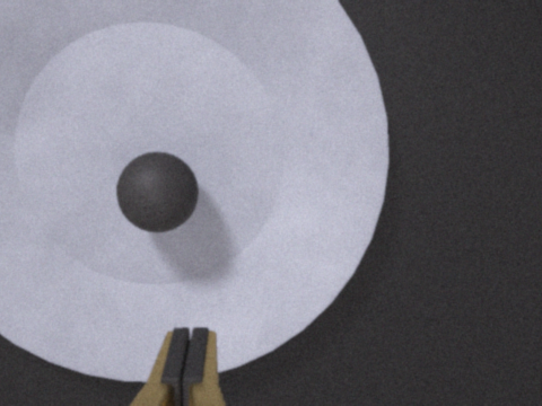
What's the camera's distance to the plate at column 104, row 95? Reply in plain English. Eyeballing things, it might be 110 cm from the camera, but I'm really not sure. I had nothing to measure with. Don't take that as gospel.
The camera is separated from the plate at column 104, row 95 by 27.9 cm.
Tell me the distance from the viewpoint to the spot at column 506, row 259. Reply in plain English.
The spot at column 506, row 259 has a depth from the camera of 32.7 cm.
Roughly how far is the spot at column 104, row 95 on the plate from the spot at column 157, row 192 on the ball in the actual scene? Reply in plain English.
The direct distance between the spot at column 104, row 95 on the plate and the spot at column 157, row 192 on the ball works out to 6.5 cm.
